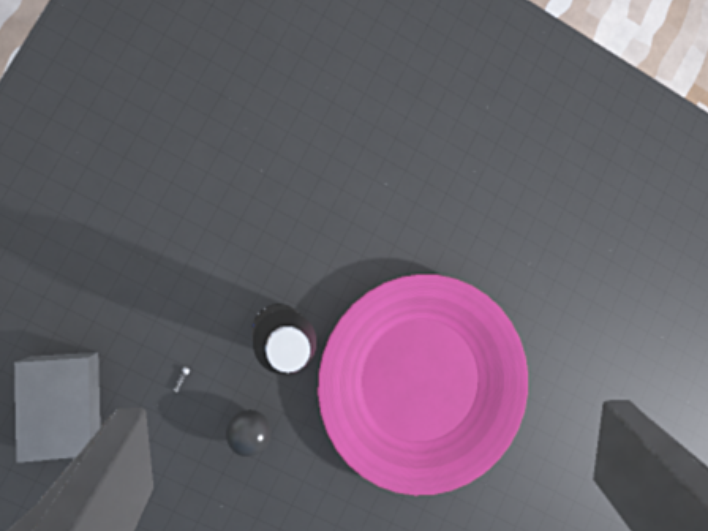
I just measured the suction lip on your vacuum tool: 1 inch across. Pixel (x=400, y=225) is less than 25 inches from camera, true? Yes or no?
yes
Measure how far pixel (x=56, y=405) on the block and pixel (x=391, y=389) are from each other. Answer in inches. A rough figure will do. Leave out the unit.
12
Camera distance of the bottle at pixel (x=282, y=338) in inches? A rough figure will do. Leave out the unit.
15
